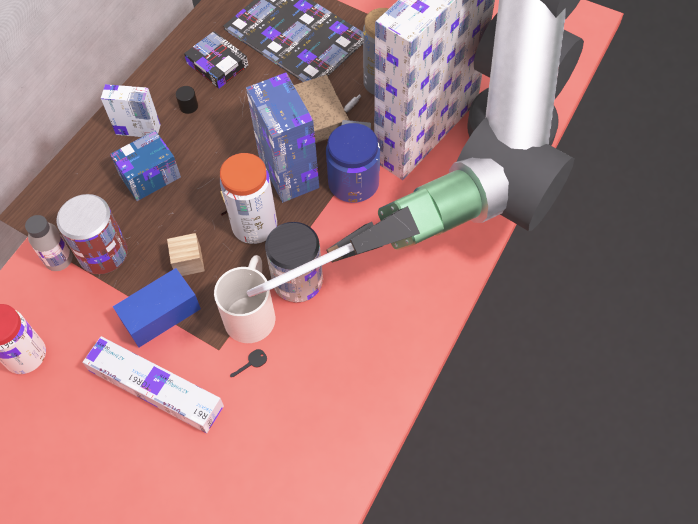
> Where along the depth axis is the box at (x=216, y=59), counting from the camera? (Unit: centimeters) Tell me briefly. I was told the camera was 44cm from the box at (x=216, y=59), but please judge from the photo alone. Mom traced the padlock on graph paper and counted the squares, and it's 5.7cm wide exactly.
I'd say 145.3cm.
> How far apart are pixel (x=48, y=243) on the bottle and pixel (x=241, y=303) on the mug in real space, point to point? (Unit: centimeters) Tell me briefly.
I'd say 28.4cm.
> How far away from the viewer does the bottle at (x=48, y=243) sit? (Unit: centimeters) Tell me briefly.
123.6cm from the camera.
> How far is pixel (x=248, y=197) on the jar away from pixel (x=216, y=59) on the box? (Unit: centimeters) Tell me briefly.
My estimate is 36.2cm.
